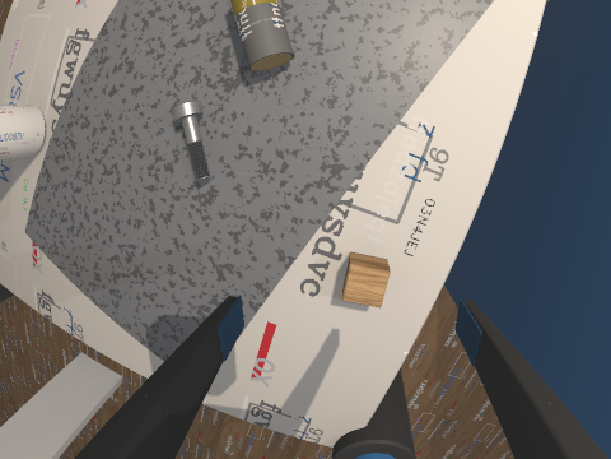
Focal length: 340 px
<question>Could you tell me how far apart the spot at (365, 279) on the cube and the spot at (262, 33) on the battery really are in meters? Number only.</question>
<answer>0.181</answer>
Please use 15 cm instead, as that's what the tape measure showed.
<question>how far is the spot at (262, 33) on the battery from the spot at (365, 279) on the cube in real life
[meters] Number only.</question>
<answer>0.15</answer>
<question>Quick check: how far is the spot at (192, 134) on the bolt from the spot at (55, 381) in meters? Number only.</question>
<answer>1.389</answer>
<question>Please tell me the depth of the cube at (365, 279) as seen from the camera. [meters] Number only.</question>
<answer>0.195</answer>
